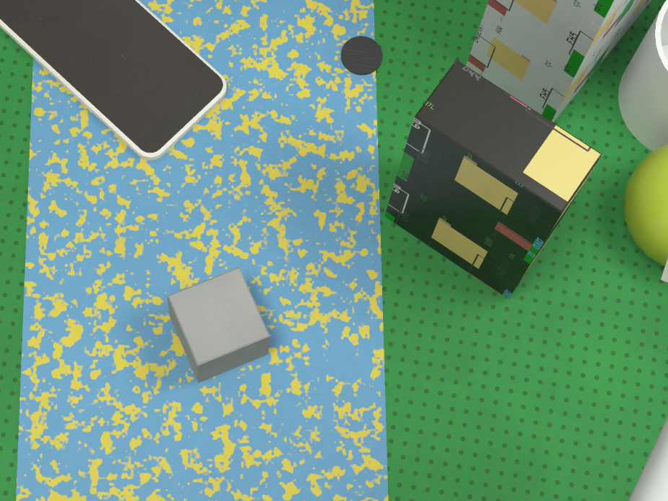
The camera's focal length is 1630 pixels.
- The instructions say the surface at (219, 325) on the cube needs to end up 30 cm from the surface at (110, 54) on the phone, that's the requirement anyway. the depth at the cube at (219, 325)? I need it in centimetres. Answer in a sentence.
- The cube at (219, 325) sits about 89.7 cm away.
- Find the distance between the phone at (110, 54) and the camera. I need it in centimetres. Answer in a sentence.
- It's 98 cm away.
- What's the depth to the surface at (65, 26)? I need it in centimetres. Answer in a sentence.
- The depth is 98.3 cm.
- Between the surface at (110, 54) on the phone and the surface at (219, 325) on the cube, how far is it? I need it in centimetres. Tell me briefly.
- ~19.3 cm
